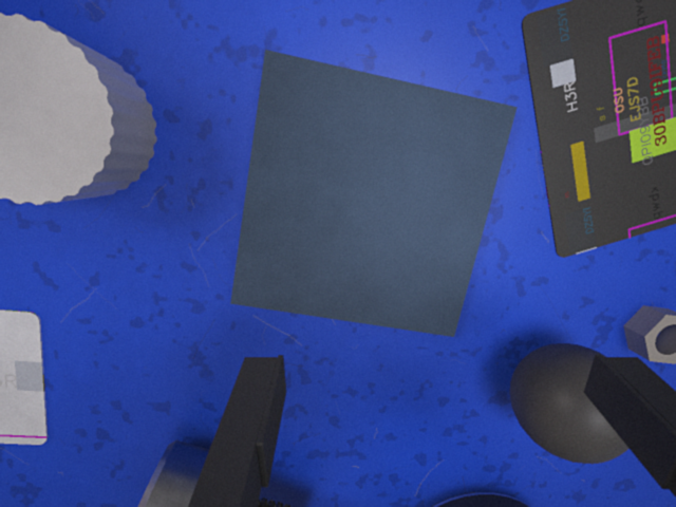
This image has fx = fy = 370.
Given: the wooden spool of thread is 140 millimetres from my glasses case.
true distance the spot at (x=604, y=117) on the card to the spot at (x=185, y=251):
155 millimetres.
